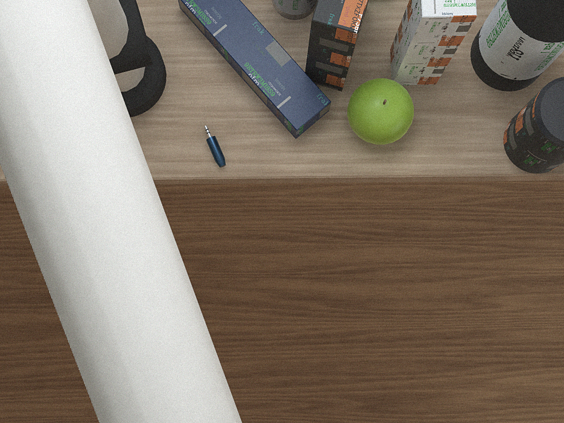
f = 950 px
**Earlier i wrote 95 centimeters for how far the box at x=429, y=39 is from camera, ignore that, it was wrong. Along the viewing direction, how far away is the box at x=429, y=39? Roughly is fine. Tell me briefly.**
It's 83 centimeters away.

